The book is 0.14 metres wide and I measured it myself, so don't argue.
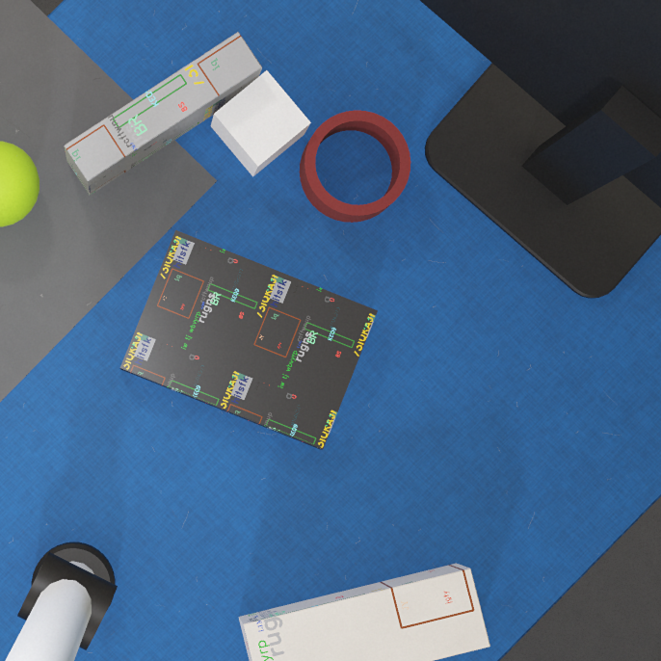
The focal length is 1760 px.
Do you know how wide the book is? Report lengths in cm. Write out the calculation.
Actual size ≈ 14.0 cm (as stated)
There's nothing to calculate: the width is 14.0 cm.
